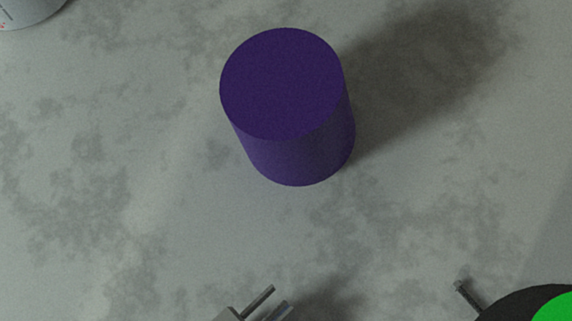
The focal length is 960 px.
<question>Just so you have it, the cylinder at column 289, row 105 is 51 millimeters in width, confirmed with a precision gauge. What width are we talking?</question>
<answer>51 millimeters.</answer>
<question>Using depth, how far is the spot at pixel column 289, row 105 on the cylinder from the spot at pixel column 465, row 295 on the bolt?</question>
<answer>111 millimeters.</answer>
